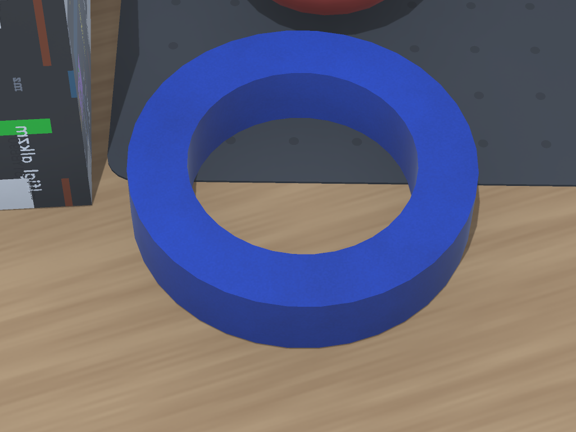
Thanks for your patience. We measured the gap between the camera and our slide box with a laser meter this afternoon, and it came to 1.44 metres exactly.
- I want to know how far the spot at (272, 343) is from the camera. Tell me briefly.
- Approximately 0.515 metres.
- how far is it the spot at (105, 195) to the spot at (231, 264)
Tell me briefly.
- About 0.068 metres apart.
